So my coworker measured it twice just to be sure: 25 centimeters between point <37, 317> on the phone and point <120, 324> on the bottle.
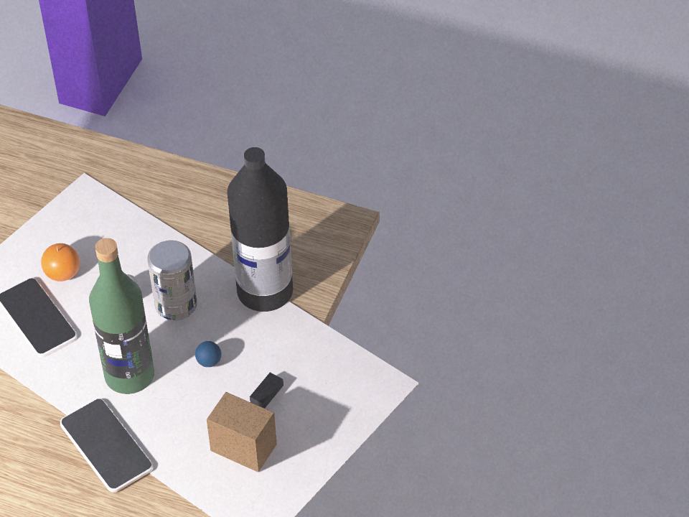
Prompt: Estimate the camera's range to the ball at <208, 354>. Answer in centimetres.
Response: approximately 257 centimeters

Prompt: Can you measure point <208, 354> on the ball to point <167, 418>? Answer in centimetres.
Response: approximately 11 centimeters

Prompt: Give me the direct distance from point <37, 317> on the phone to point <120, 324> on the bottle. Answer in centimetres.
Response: 25 centimeters

